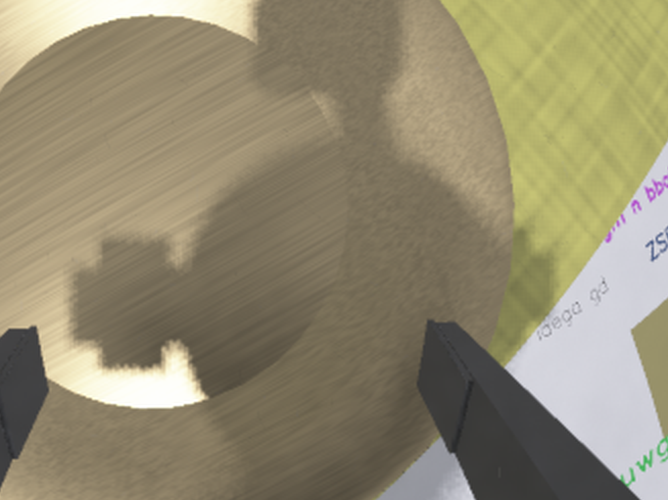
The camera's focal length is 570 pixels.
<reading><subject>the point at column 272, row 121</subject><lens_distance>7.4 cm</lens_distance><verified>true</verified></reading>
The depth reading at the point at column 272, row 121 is 7.4 cm.
